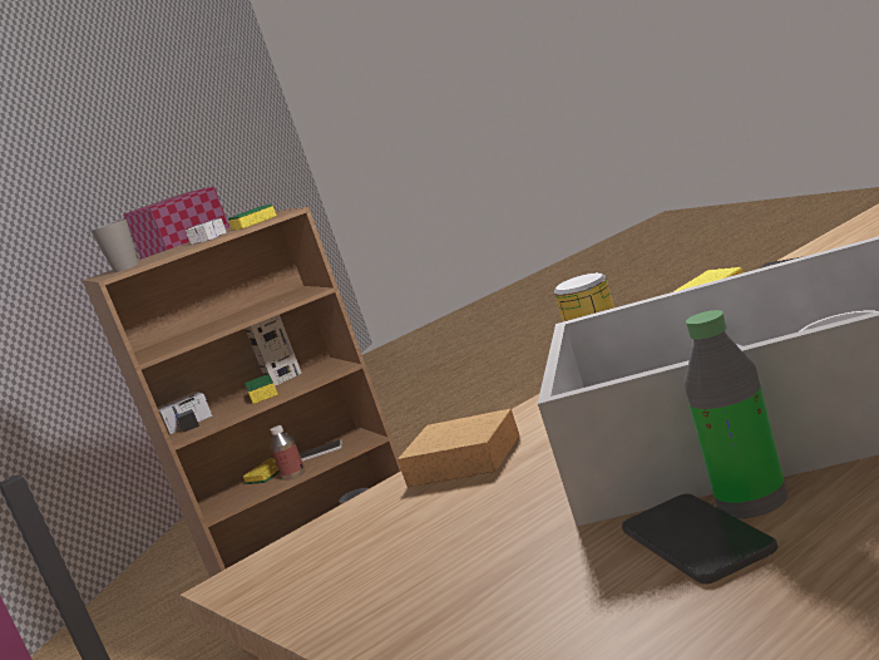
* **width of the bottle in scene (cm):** 6
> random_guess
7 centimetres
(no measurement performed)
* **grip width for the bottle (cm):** 6
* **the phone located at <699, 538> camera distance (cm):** 88
